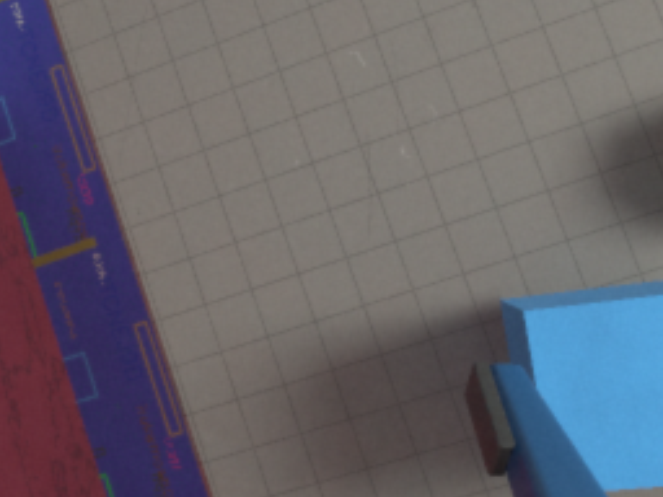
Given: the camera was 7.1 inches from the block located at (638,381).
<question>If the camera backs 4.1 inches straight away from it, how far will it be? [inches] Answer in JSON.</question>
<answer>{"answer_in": 11.2}</answer>
